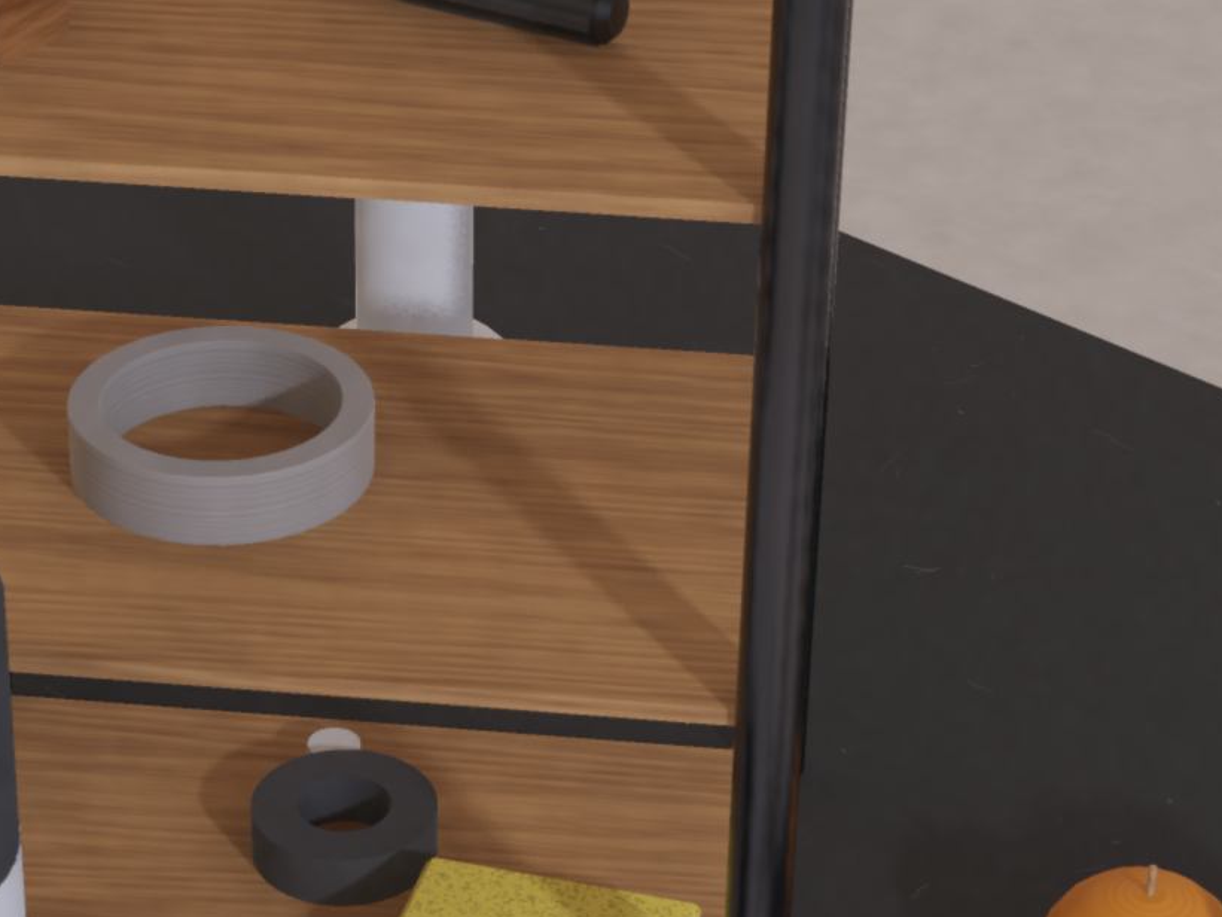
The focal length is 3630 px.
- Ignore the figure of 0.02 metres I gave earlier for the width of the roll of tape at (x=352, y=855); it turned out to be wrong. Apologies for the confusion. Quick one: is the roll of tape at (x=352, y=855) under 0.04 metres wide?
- No.
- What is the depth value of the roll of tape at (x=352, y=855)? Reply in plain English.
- Somewhere near 1.2 metres.
